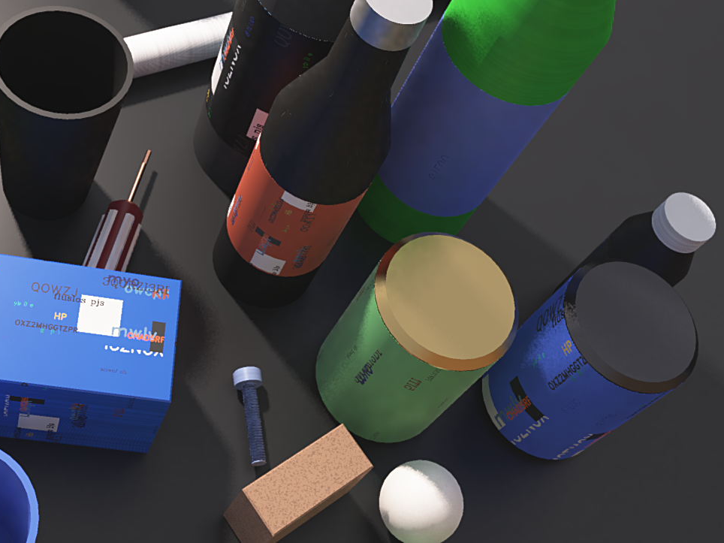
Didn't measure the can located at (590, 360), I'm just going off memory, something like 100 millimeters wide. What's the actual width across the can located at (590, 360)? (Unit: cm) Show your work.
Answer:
Distance from the camera: about 55.0 cm
Edge pixels: (538, 310), (637, 413)
Apparent span = sqrt((637 - 538)^2 + (413 - 310)^2) = 143 px
Focal length: about 1080 px
Physical span = distance from the camera * apparent span / focal length = 55.0 * 143 / 1080 = 7.3 cm
